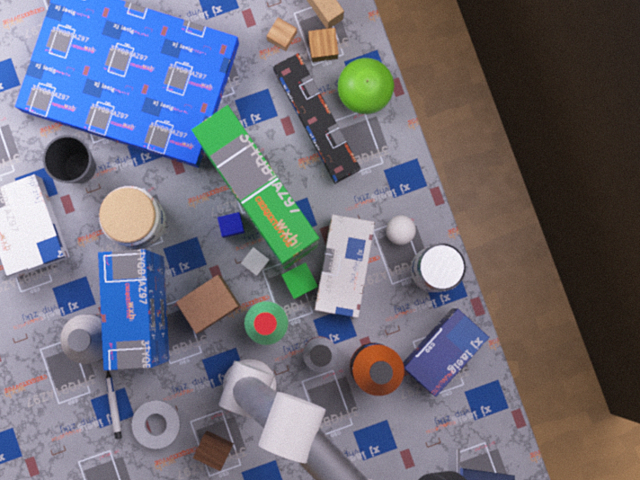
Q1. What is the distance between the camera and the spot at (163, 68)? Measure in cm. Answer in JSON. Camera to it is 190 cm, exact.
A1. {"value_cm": 190}

